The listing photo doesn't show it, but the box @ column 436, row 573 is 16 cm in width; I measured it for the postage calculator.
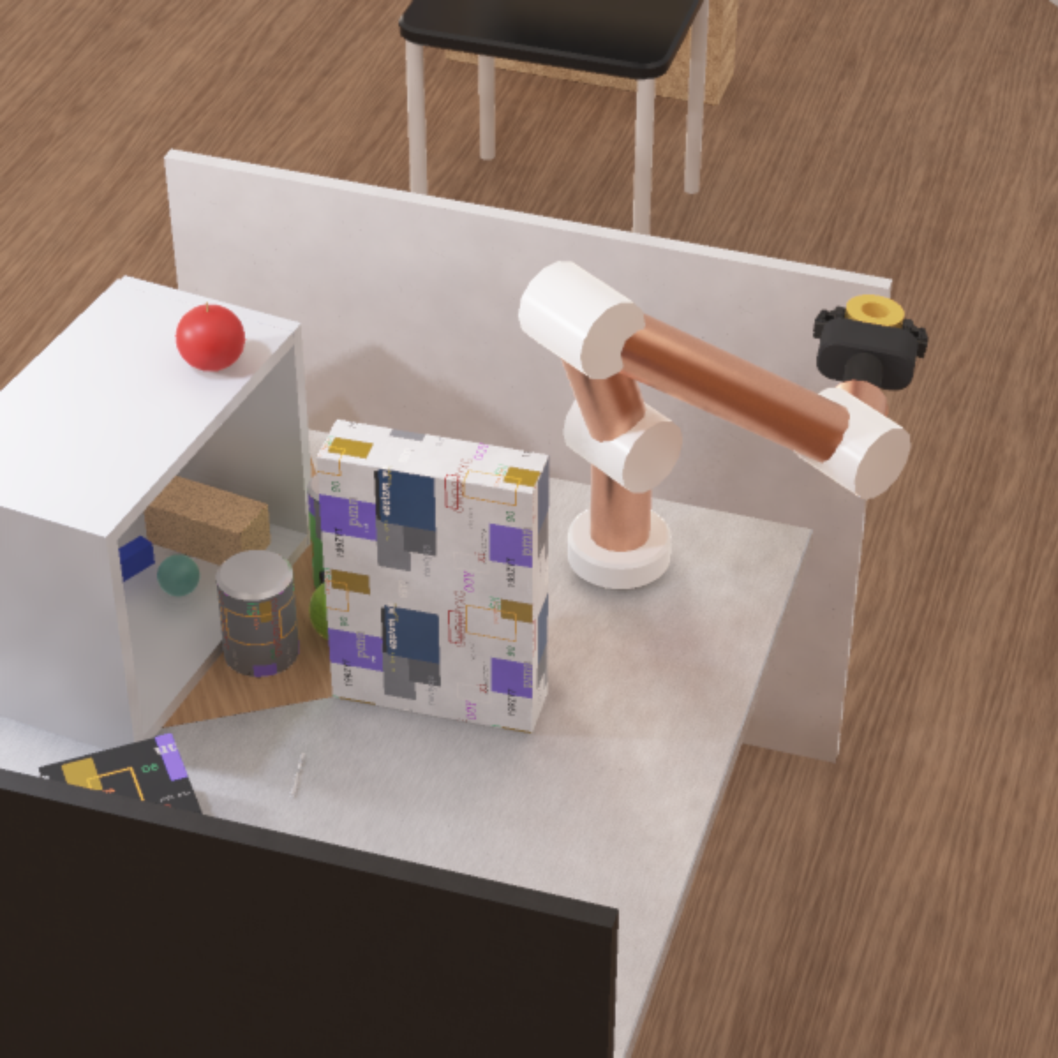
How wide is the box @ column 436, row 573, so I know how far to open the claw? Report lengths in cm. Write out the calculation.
Real size ≈ 16.0 cm (from the question)
No estimate is needed, so the answer is 16.0 cm.
